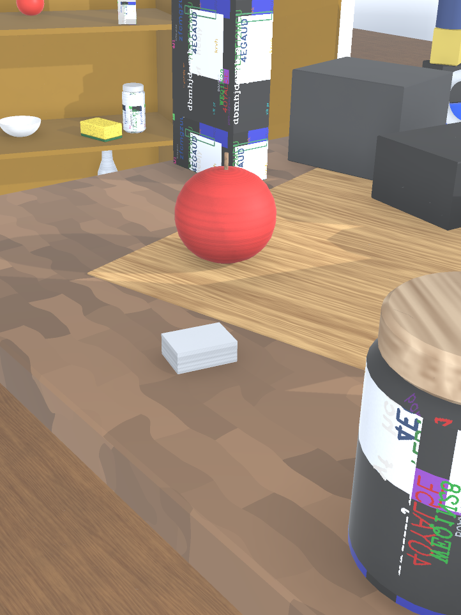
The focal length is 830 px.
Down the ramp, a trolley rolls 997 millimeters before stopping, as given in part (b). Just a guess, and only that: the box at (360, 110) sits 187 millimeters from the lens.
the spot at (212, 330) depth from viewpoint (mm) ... 416
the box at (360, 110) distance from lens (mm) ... 660
